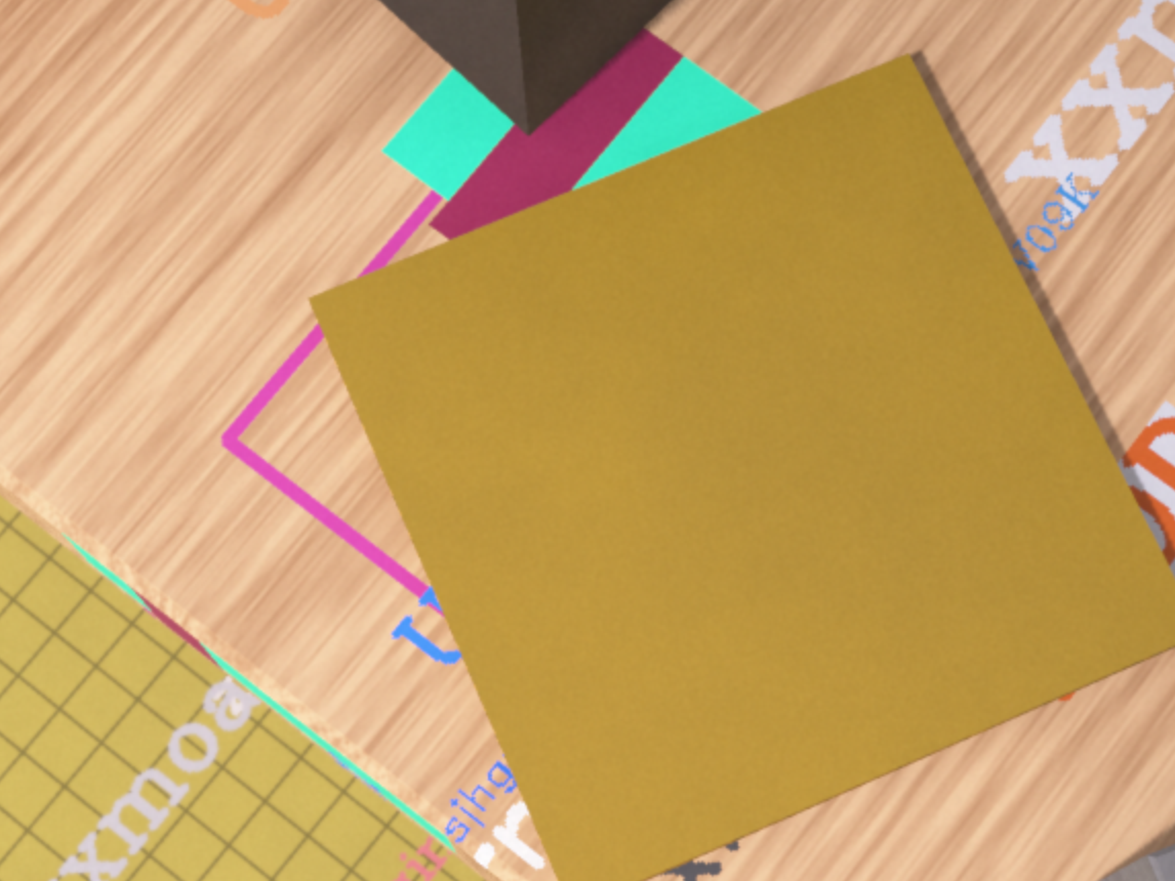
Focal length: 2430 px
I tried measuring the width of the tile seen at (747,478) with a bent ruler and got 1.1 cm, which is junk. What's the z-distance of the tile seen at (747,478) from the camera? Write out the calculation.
Physical span ≈ 9.1 cm
Edge pixels: (439, 605), (1055, 341)
Span in pixels = √((1055 − 439)² + (605 − 341)²) = 670 px
Depth = focal length × physical span ÷ span in pixels = 2430 × 9.1 ÷ 670 = 33.0 cm
